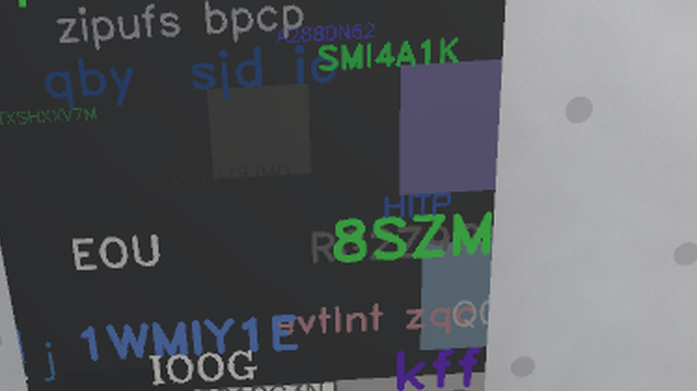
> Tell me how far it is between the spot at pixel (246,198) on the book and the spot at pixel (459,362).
74 millimetres
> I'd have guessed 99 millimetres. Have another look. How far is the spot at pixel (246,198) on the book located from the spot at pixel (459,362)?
74 millimetres
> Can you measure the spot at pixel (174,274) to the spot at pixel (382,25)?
80 millimetres
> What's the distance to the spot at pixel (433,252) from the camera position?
198 millimetres
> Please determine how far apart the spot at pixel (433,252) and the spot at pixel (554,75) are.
55 millimetres
